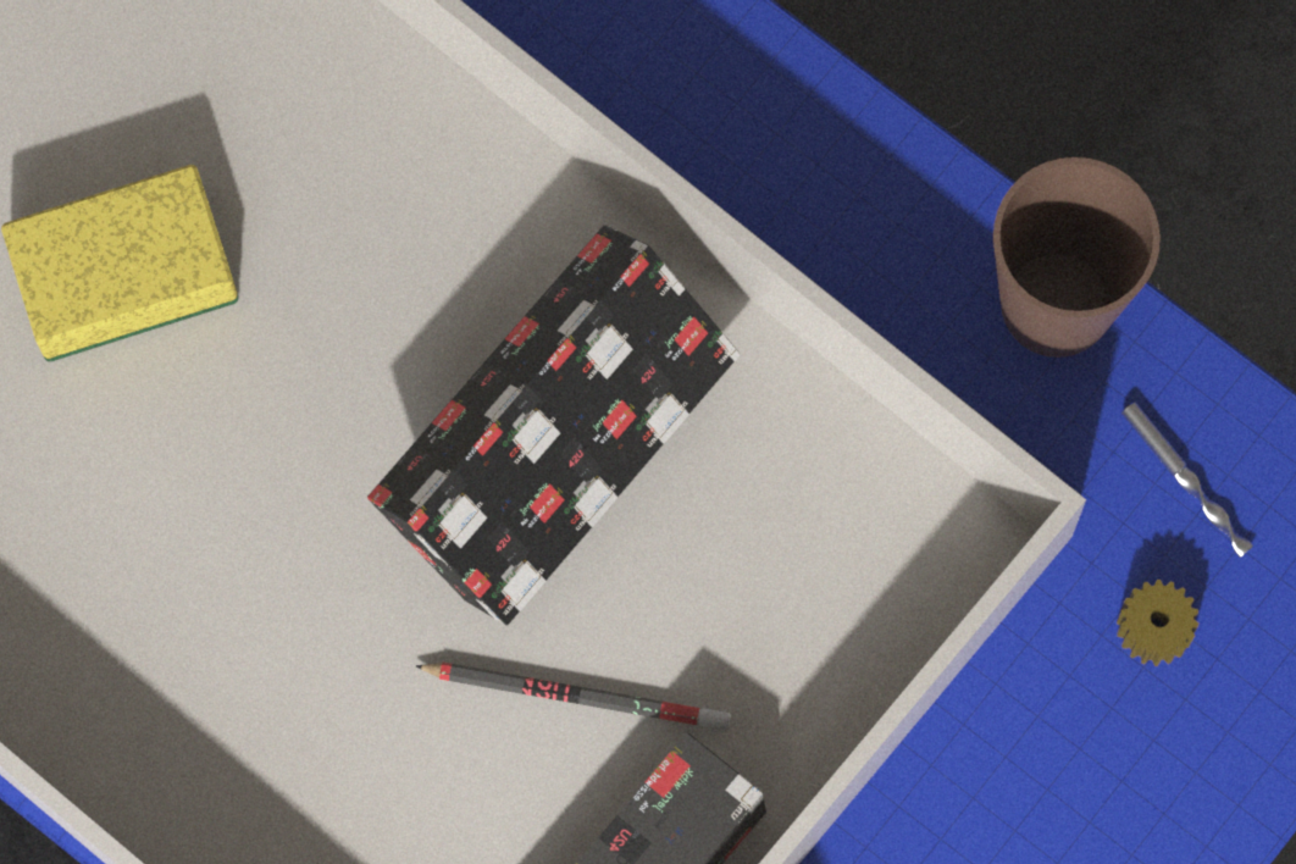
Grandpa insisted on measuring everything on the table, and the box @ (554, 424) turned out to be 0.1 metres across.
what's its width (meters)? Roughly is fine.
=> 0.1 metres
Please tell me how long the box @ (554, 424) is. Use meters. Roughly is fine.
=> 0.2 metres
